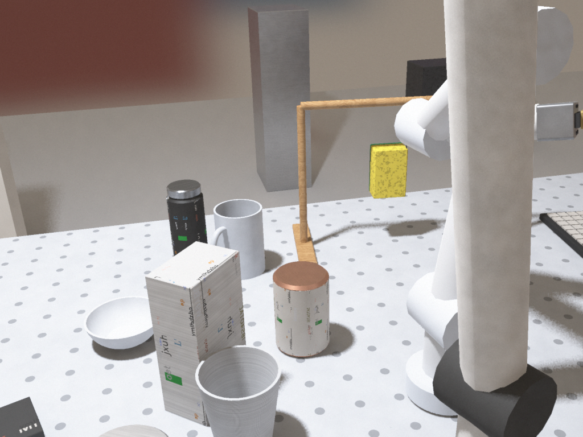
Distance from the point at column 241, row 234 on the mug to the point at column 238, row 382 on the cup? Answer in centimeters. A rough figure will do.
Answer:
Measured point to point, the point at column 238, row 382 on the cup and the point at column 241, row 234 on the mug are 32 centimeters apart.
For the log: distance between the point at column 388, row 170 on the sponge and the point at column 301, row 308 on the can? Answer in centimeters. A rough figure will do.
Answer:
Between the point at column 388, row 170 on the sponge and the point at column 301, row 308 on the can, the distance is 37 centimeters.
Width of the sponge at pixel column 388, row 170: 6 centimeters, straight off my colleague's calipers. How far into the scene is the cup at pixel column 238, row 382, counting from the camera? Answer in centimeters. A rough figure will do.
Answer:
Along the camera's viewing axis, the cup at pixel column 238, row 382 is 64 centimeters out.
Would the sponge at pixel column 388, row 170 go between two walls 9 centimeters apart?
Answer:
yes
